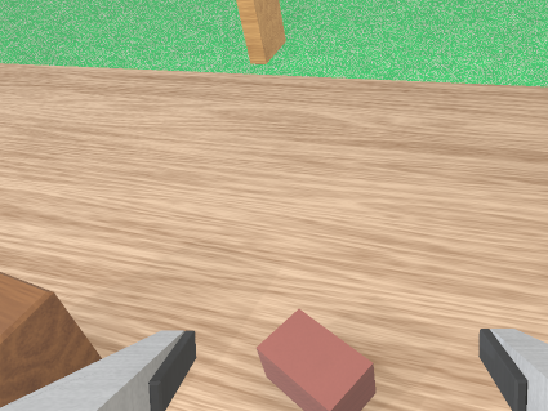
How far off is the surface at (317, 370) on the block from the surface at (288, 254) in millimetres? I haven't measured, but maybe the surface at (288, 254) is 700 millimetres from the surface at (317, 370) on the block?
about 80 millimetres
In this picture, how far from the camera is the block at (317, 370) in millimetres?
about 174 millimetres
